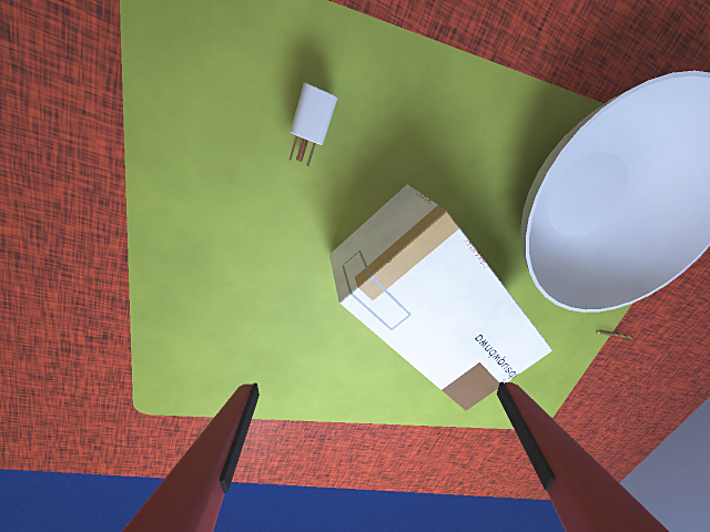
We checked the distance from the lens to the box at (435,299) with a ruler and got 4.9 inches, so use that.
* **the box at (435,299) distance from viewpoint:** 4.9 inches.
